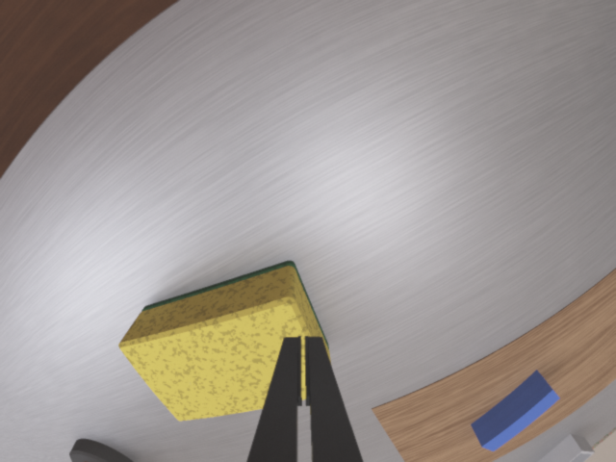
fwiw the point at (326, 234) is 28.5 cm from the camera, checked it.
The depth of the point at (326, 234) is 28.5 cm.
